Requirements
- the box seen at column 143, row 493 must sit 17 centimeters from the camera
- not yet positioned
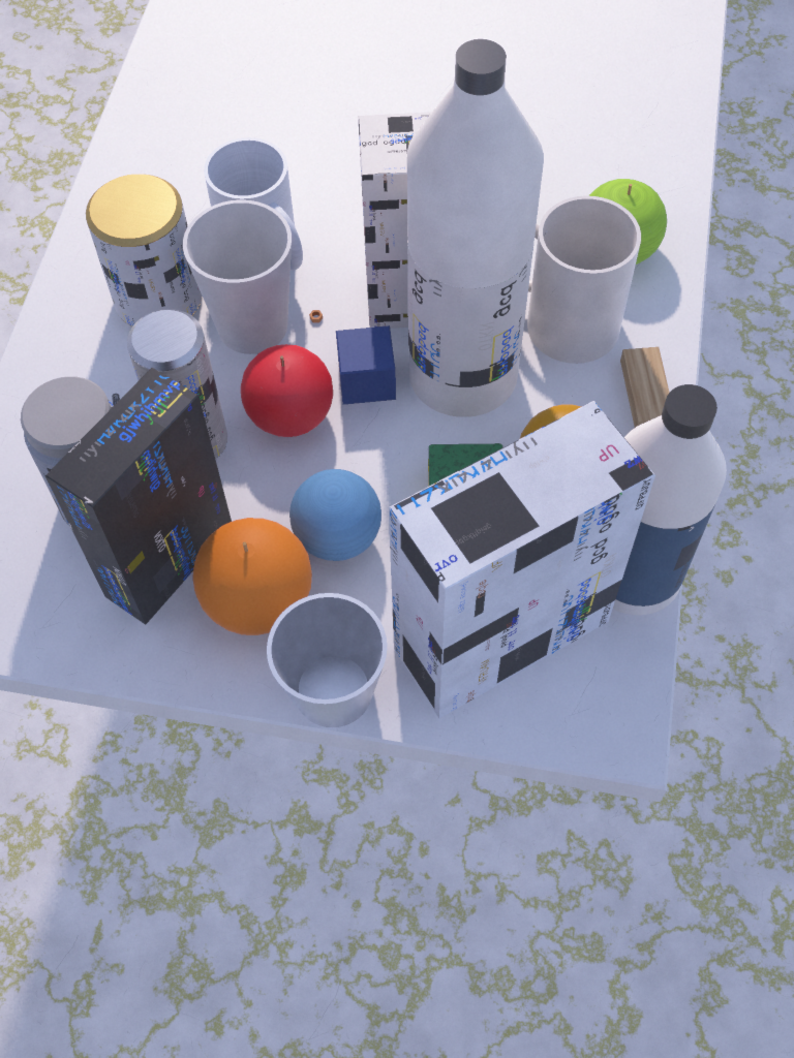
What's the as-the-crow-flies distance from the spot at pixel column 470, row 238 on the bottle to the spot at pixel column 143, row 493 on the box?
About 26.7 centimeters, straight-line.
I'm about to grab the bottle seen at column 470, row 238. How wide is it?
That'd be about 8.5 centimeters.
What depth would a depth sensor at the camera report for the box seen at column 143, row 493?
That's 79.1 centimeters.
